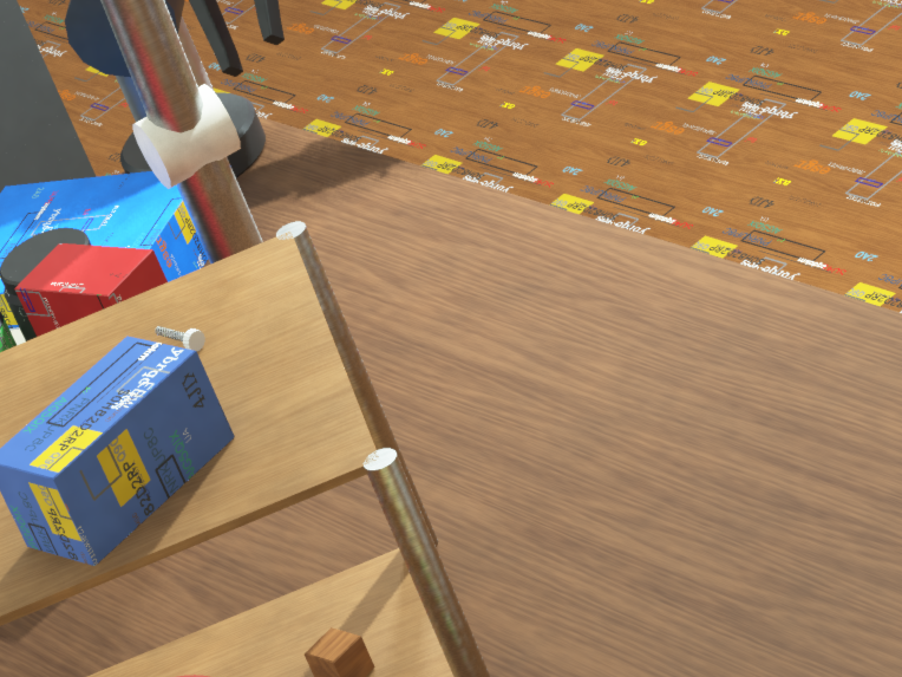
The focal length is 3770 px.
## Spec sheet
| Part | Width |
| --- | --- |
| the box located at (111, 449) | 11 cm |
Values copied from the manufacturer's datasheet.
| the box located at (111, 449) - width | 11 cm |
